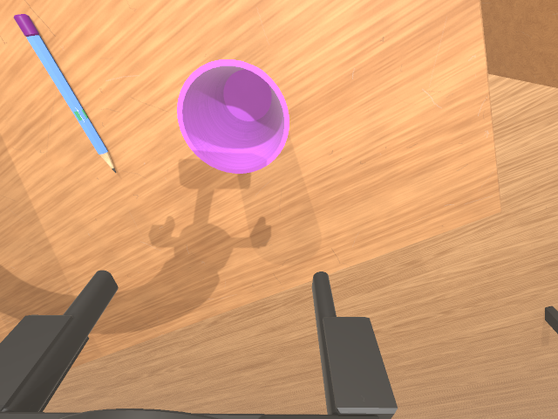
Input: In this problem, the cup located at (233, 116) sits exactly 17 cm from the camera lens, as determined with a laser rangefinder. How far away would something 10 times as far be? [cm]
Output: 170
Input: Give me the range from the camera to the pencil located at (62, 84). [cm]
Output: 15.8
